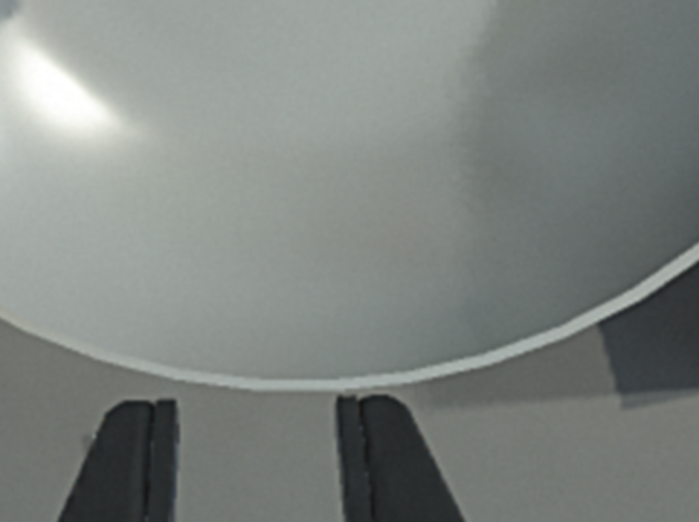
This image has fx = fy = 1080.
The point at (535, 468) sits 288 mm from the camera.
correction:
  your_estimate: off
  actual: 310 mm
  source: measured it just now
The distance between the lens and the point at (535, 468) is 310 mm.
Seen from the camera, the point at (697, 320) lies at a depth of 273 mm.
